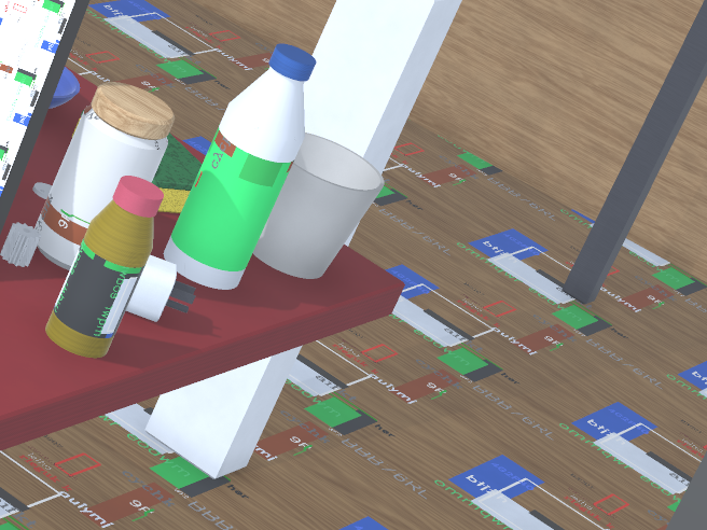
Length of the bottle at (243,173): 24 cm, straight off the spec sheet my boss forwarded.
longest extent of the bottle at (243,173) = 24 cm.
